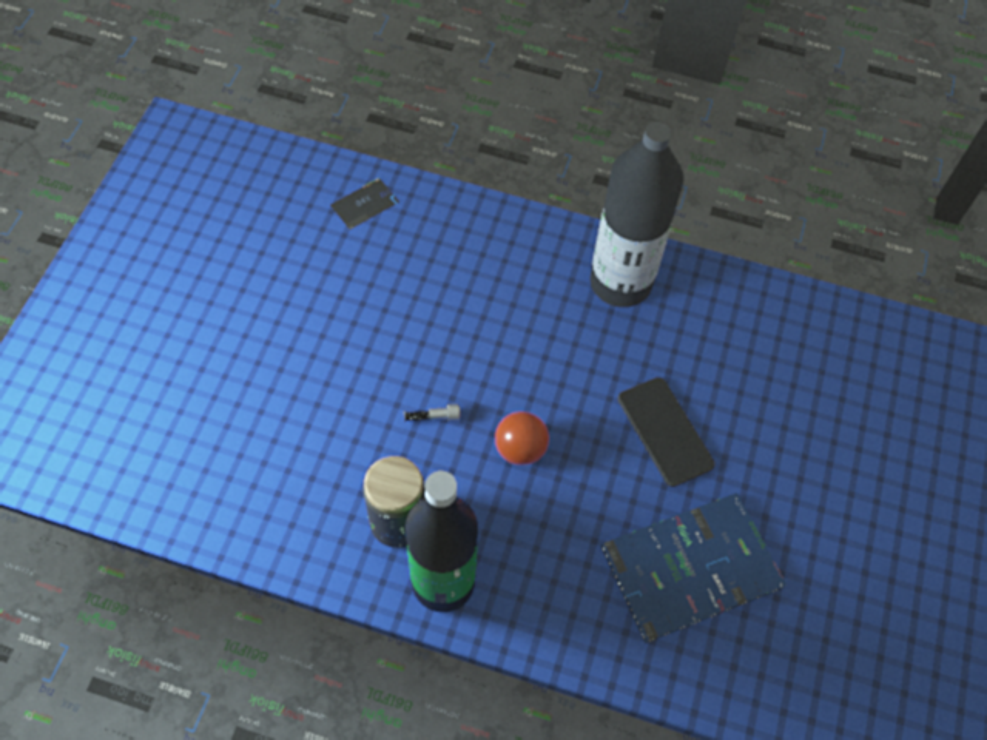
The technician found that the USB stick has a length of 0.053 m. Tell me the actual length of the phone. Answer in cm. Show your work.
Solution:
Depth: about 140.7 cm
Opposite edges: (639, 385), (693, 478)
Apparent size = sqrt((693 - 639)^2 + (478 - 385)^2) = 108 px
Focal length: about 1100 px
Physical size = depth * apparent size / focal length = 140.7 * 108 / 1100 = 13.8 cm
